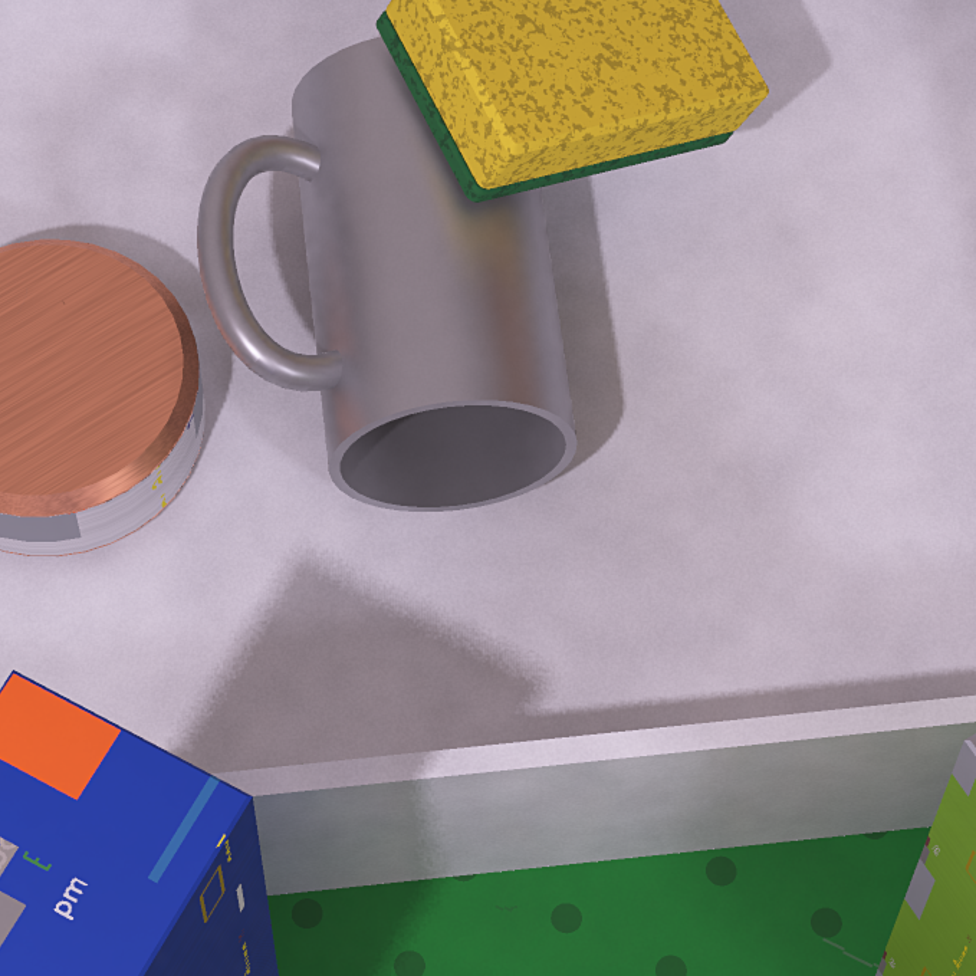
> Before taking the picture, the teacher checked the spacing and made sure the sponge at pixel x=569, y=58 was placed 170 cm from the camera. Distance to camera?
170 cm
